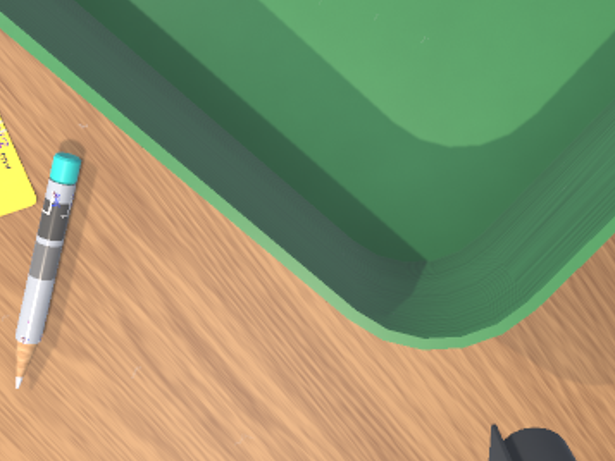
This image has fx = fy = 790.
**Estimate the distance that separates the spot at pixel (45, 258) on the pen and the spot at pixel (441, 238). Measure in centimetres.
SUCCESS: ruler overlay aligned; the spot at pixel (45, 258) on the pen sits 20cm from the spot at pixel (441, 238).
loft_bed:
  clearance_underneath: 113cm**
20cm

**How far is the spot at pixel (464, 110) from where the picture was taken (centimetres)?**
38cm

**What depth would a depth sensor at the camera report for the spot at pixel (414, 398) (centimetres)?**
43cm

